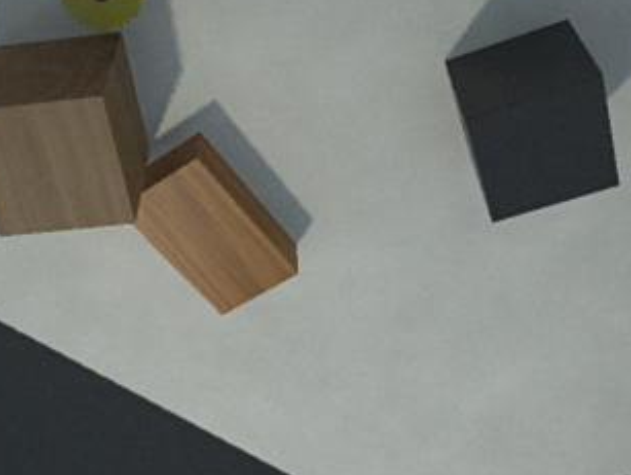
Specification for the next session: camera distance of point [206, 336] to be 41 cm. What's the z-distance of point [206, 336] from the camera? About 36.8 cm
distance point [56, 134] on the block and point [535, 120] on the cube About 14 cm
